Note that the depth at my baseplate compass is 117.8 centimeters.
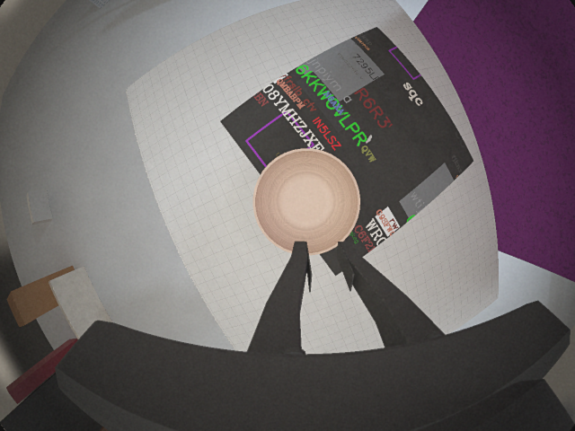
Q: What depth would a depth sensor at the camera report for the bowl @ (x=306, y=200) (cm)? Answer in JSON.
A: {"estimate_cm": 30.3}
